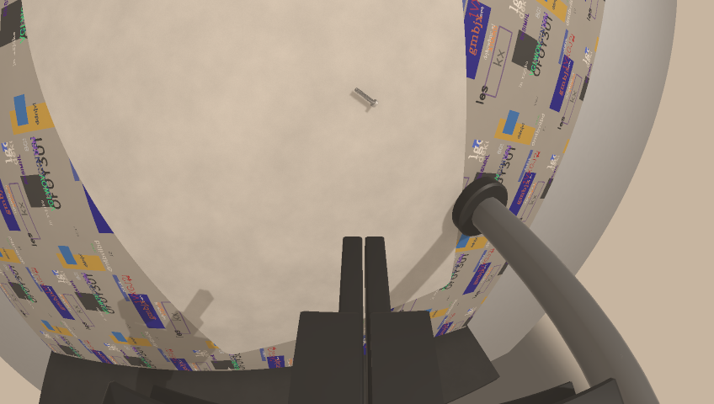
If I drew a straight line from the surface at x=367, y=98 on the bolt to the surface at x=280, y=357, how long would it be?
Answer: 464 mm
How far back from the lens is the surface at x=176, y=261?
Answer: 272 mm
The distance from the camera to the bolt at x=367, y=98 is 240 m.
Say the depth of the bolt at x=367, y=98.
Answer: That 240 m doesn't fit this picture. I'd estimate 238 mm.
